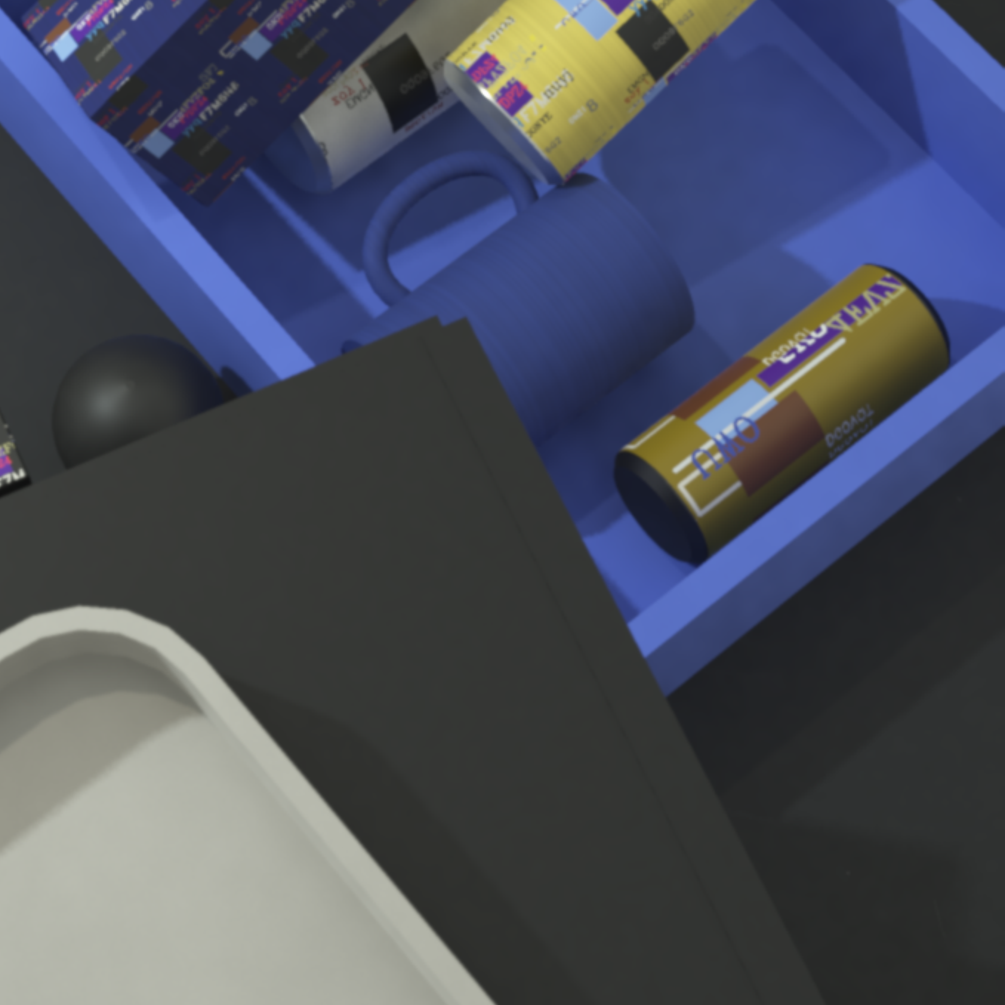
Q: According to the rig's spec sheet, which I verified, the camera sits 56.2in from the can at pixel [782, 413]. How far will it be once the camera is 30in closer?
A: It works out to 26.2in.
